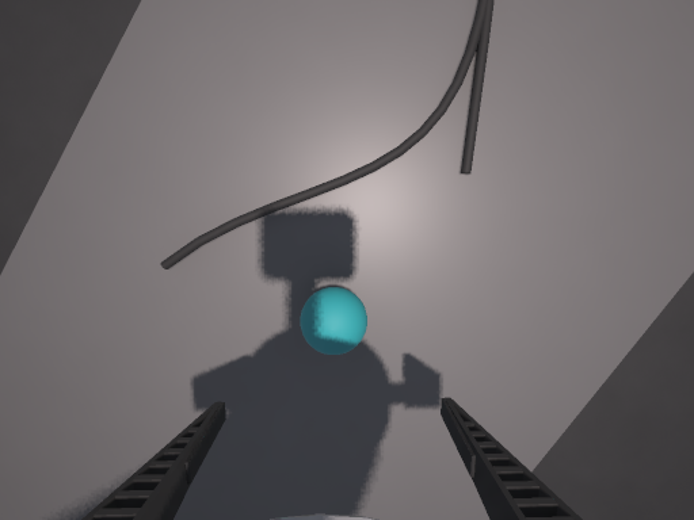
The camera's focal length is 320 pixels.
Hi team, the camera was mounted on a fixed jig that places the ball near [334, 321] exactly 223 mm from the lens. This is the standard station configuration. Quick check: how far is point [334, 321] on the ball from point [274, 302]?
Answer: Straight line: 75 mm.
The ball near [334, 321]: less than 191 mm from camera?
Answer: no
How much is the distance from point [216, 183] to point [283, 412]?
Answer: I get 209 mm.
